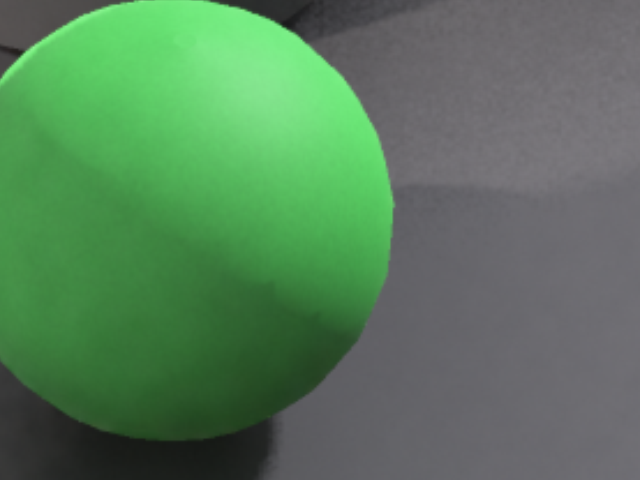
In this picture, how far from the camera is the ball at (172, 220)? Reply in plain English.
0.804 m, roughly.
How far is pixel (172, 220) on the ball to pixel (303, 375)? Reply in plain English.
Somewhere around 0.031 m.
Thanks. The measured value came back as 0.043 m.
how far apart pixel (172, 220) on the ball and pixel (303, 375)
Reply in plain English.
You said it's 0.043 m.
